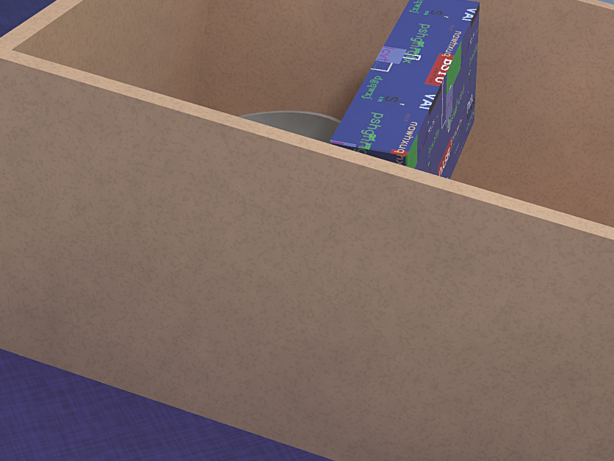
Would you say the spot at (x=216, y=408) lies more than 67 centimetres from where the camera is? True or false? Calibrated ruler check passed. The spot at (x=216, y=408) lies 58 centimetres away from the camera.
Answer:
false
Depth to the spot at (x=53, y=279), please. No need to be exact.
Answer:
57 centimetres
